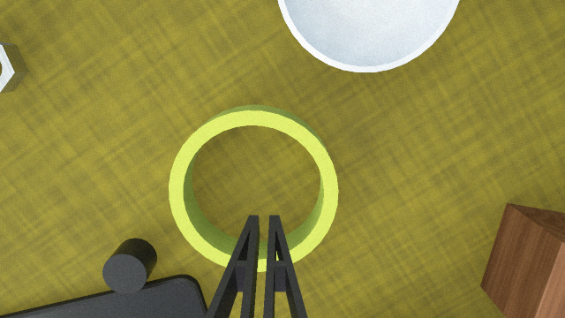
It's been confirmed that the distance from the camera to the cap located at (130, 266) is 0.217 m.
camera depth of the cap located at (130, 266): 0.217 m.
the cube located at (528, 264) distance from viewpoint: 0.201 m.
